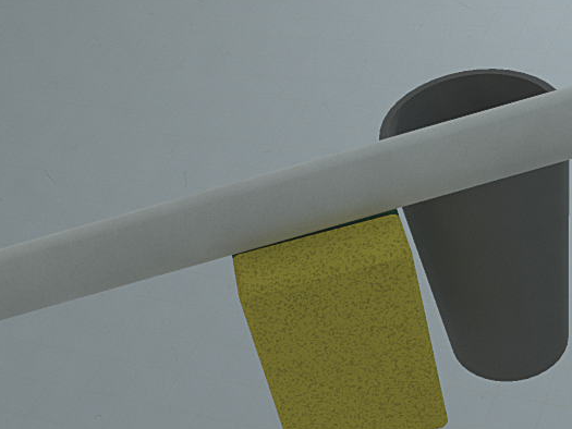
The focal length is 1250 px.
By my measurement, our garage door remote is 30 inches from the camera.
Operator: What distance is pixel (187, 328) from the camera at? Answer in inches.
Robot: 37.9 inches from the camera.
